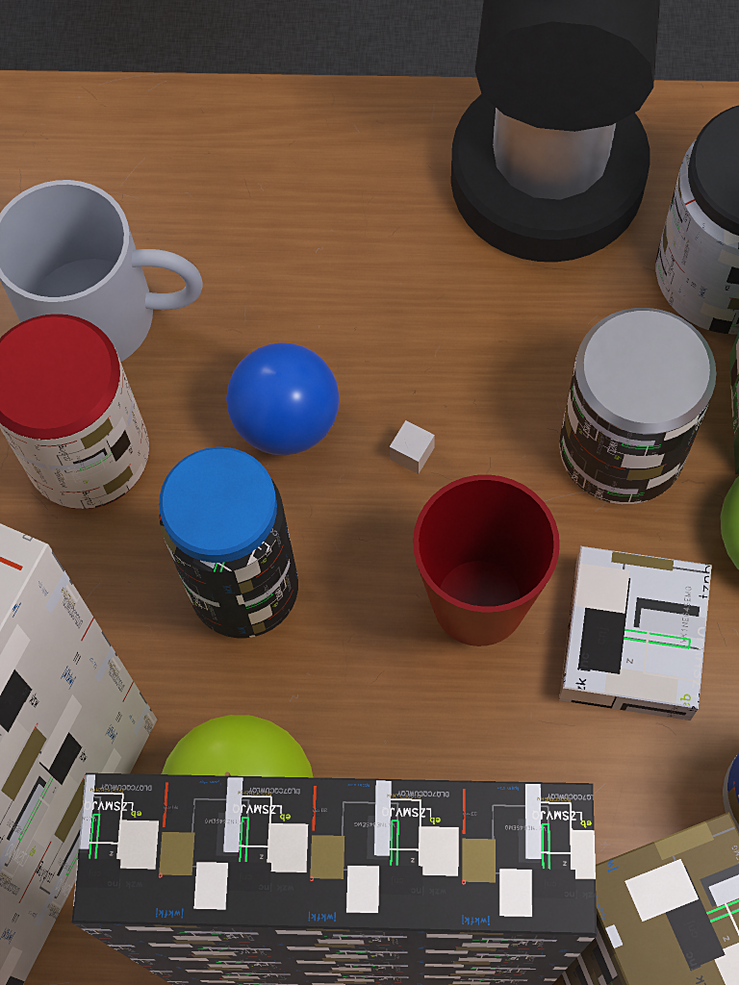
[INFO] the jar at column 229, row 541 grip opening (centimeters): 6
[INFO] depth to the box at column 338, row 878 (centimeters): 58.5
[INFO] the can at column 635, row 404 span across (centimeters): 7.2
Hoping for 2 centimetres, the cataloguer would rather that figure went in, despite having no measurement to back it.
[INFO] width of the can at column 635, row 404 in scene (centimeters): 7.2
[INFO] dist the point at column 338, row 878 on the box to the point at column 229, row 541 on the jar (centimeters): 23.7
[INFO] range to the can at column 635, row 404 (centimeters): 83.8
